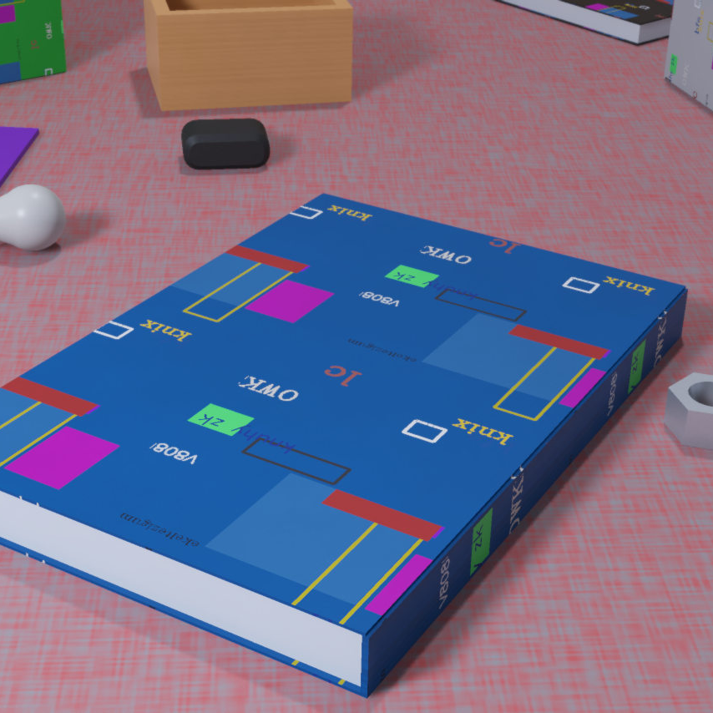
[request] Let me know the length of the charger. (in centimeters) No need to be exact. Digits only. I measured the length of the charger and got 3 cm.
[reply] 3
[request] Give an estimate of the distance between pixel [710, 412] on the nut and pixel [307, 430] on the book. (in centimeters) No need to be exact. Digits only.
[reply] 10
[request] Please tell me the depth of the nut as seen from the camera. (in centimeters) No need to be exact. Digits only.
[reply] 36
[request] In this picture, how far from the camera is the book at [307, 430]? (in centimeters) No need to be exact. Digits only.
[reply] 34
